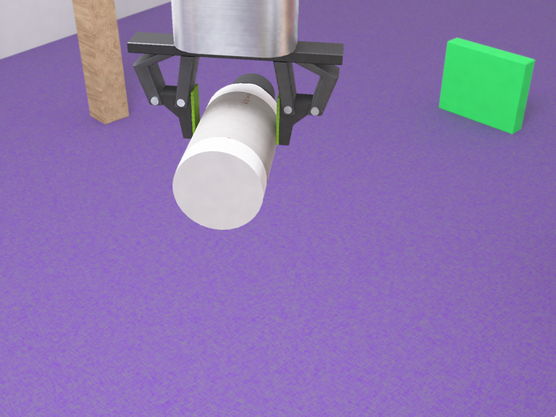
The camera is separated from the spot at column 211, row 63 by 337 centimeters.
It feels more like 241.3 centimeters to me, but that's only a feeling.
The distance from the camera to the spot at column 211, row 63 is 337 centimeters.
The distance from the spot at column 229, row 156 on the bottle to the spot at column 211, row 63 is 311.1 centimeters.
